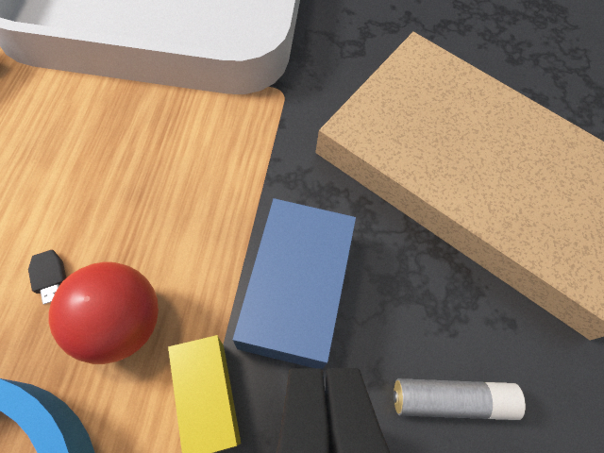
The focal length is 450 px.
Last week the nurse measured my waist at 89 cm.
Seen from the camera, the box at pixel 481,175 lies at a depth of 21 cm.
